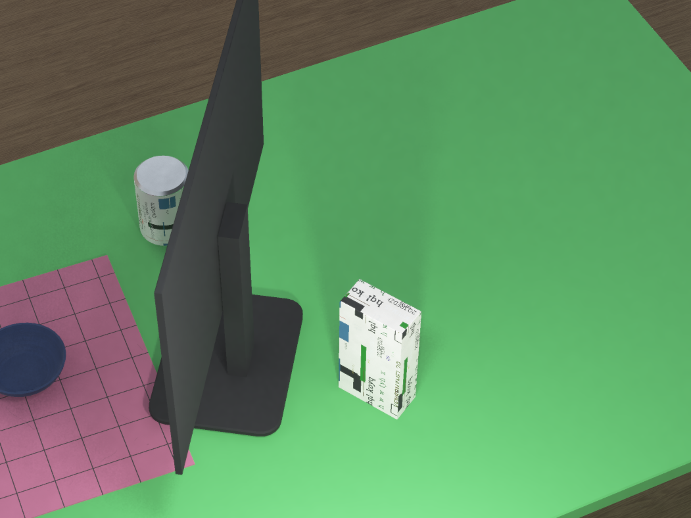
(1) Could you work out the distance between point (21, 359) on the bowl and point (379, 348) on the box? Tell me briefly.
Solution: Roughly 0.48 metres in a straight line.
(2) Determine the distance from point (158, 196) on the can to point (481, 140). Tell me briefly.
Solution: roughly 0.5 metres
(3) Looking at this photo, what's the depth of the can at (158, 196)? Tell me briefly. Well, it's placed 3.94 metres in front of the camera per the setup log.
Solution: The depth is 3.94 metres.
